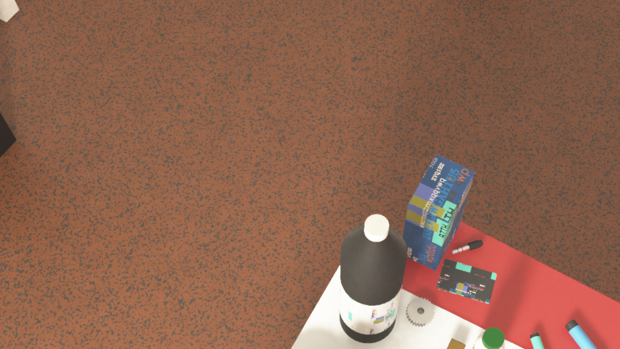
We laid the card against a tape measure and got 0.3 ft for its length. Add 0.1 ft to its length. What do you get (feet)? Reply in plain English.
That would be 0.4 ft.

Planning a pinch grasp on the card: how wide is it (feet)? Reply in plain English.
0.2 ft

